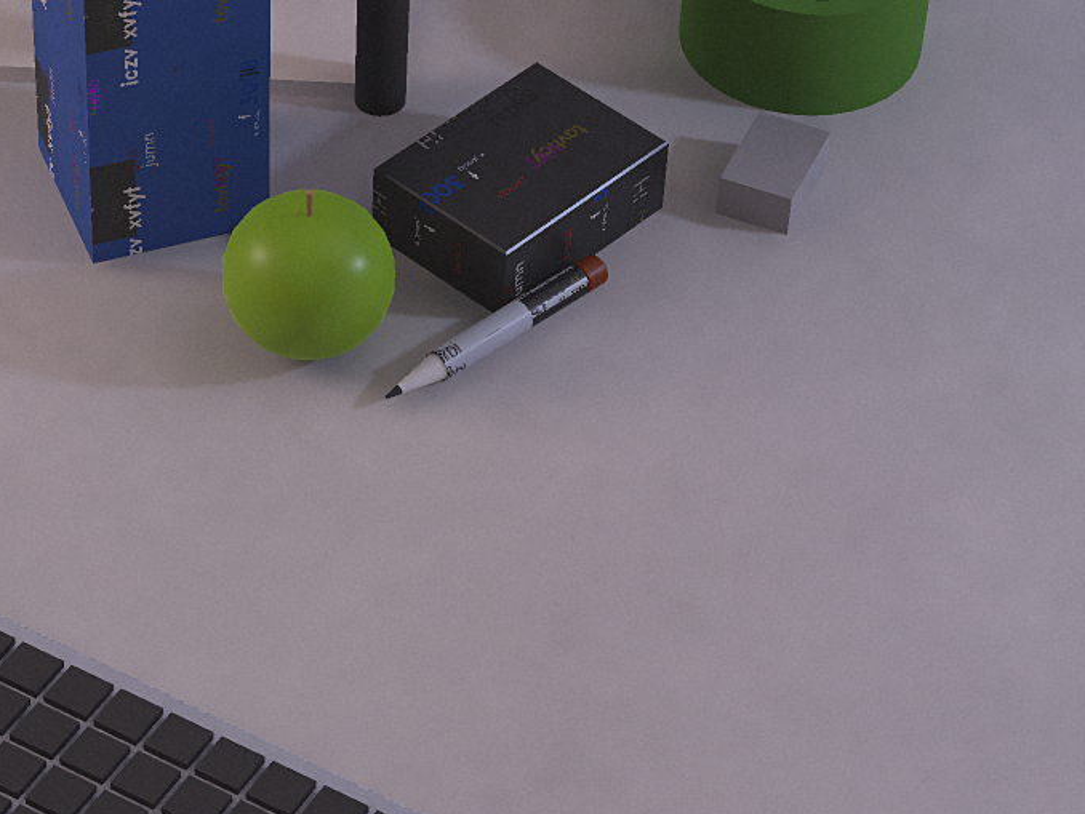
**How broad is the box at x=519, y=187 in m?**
Approximately 0.09 m

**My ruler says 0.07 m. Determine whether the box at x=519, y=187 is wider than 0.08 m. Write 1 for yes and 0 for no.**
0

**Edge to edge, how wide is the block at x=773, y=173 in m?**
Approximately 0.02 m

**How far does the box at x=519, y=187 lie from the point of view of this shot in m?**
Approximately 1.04 m

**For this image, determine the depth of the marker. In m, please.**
Approximately 1.03 m

